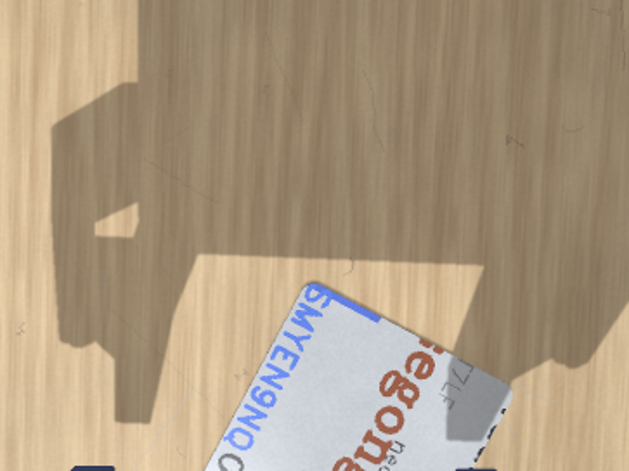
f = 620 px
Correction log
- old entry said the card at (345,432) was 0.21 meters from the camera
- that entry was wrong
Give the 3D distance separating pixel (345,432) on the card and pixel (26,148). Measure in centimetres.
The vector from pixel (345,432) on the card to pixel (26,148) has a length of 9.7 cm.
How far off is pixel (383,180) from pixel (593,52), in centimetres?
The direct distance between pixel (593,52) and pixel (383,180) works out to 5.4 cm.
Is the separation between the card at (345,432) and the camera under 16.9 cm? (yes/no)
yes
